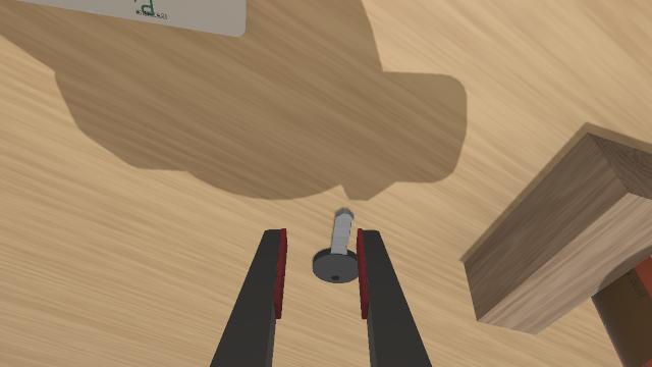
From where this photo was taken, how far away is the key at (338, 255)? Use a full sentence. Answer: The camera sees the key at (338, 255) at a depth of 18.4 centimeters.
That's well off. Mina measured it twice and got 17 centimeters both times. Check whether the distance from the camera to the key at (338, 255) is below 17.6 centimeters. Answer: yes
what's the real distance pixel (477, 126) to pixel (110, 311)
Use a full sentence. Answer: The direct distance between pixel (477, 126) and pixel (110, 311) works out to 20.4 centimeters.
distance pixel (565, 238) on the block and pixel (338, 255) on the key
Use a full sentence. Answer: Taking depth into account, pixel (565, 238) on the block and pixel (338, 255) on the key are 8.2 centimeters apart.
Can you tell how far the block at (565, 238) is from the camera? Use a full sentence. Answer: The range from the camera to the block at (565, 238) is 12.4 centimeters.
